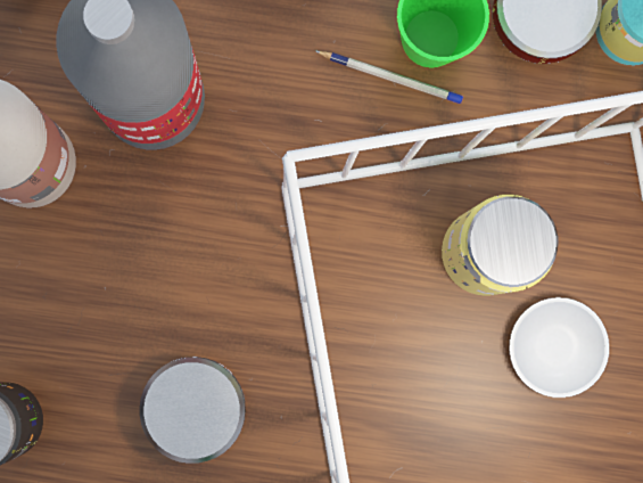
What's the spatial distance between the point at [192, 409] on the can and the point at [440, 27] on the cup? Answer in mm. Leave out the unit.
377
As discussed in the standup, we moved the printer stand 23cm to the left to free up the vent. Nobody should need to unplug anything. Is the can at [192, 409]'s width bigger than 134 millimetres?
no
